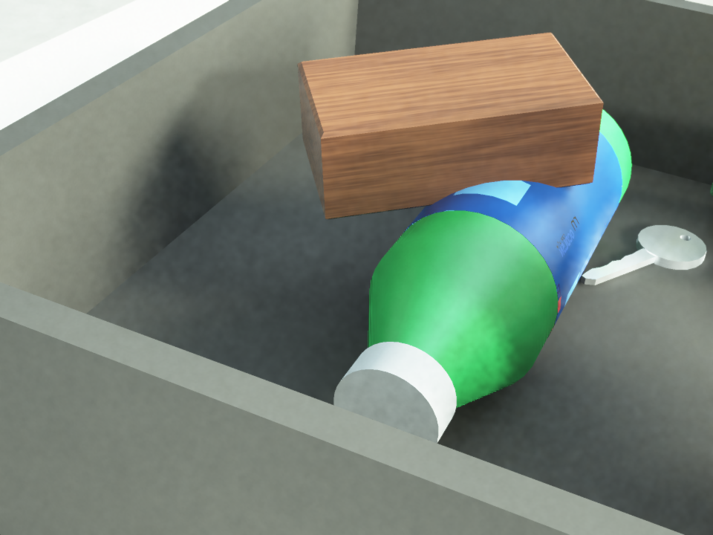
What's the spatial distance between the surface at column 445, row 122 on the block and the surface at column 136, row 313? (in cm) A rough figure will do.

12 centimetres

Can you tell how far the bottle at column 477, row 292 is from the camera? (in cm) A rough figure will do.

29 centimetres

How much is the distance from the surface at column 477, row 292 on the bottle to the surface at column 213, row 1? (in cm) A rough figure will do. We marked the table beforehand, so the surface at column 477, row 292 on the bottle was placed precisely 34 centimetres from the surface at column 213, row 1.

34 centimetres

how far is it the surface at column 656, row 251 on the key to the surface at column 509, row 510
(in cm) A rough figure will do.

21 centimetres

